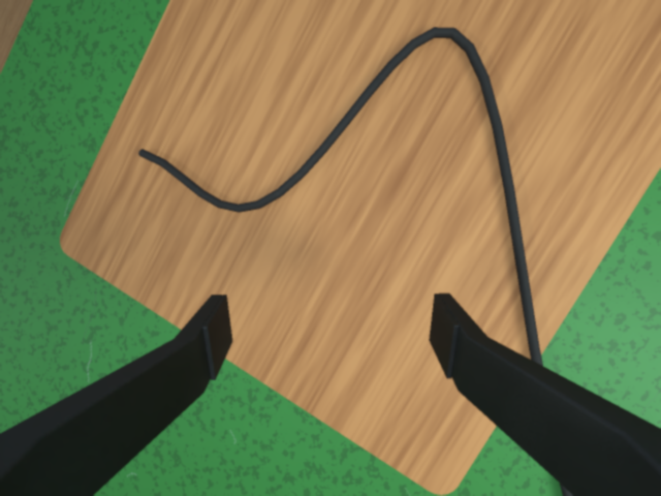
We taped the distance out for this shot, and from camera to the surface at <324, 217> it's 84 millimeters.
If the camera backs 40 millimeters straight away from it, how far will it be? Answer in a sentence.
That comes to 124 millimeters.
